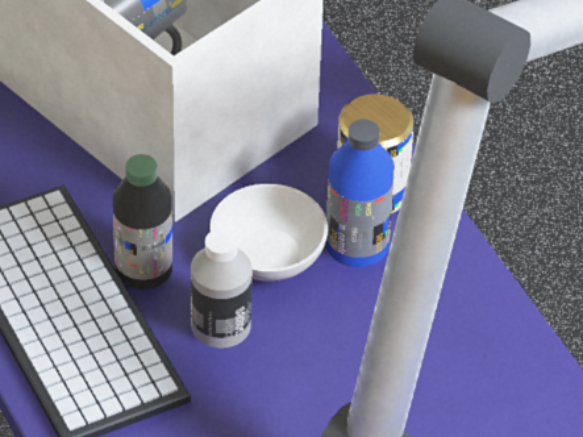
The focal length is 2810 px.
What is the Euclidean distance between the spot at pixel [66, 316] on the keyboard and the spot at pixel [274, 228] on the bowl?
Roughly 0.24m
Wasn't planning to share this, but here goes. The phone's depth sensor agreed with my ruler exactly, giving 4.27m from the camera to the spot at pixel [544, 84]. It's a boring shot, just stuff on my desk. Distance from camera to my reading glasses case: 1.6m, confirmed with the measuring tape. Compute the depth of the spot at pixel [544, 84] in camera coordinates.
4.27m
